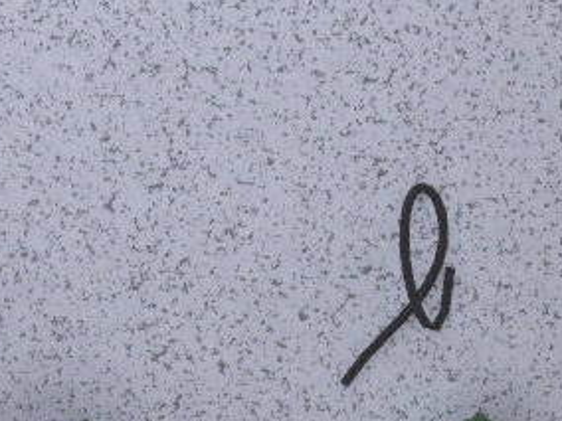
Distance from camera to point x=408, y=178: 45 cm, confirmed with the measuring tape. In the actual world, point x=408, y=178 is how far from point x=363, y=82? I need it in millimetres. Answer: About 61mm.
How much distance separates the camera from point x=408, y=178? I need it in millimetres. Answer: 450mm.
